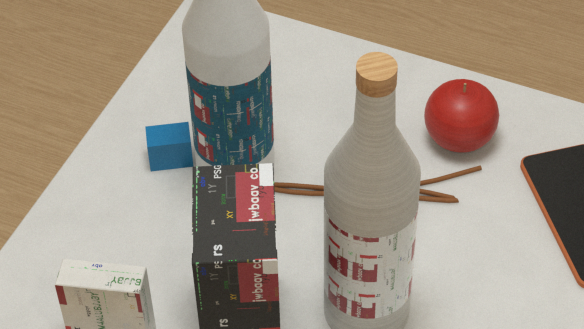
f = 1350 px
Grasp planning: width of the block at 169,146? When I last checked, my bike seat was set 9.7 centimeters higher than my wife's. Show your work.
Depth ≈ 128.6 cm
Endpoints: (147, 149), (190, 144)
Size in the image = √((190 - 147)² + (149 - 144)²) = 43 px
Actual size = depth × size in the image / focal length = 128.6 × 43 / 1350 = 4.1 cm
